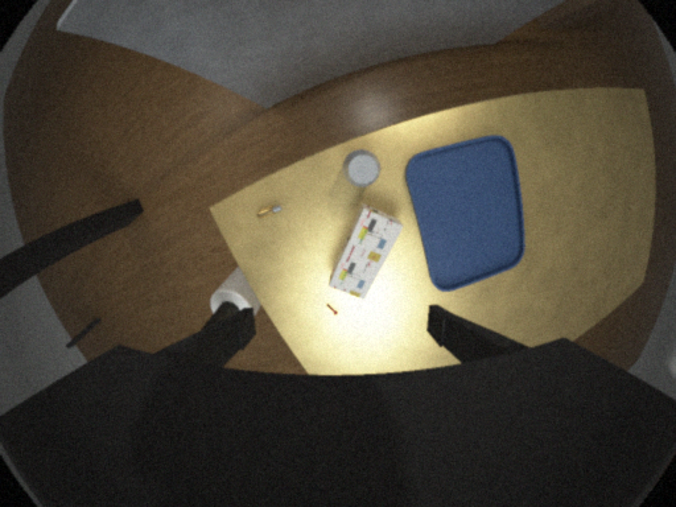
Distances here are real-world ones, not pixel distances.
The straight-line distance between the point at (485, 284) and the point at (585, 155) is 35.9 cm.
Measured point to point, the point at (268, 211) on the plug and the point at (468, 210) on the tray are 30.8 cm apart.
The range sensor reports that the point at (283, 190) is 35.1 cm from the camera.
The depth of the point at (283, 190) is 35.1 cm.
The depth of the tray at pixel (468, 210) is 34.3 cm.
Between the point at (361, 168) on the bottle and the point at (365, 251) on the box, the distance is 13.2 cm.
